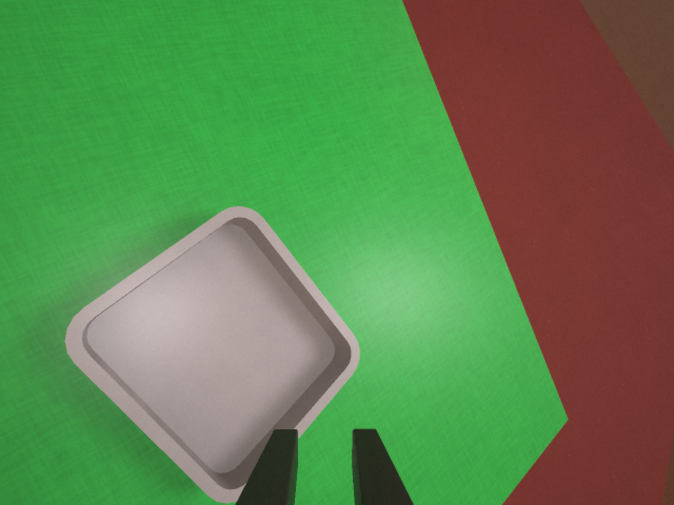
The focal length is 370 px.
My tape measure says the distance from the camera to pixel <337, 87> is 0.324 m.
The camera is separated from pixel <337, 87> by 0.324 m.
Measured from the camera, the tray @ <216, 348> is 0.245 m away.
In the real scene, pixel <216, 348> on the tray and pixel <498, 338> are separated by 0.282 m, point to point.
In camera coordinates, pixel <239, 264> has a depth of 0.259 m.
